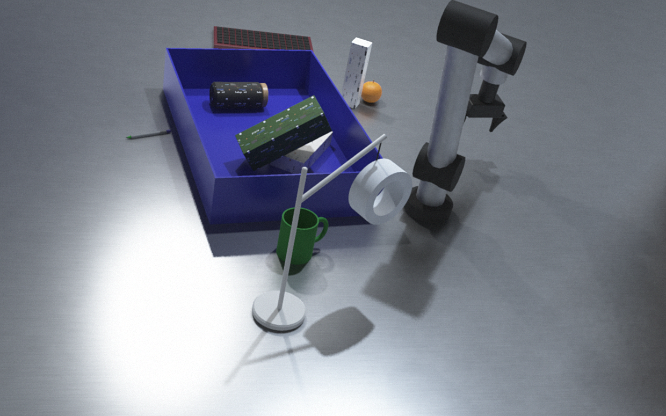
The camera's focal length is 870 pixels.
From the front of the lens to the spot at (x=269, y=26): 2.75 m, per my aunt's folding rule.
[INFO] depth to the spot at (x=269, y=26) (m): 2.75
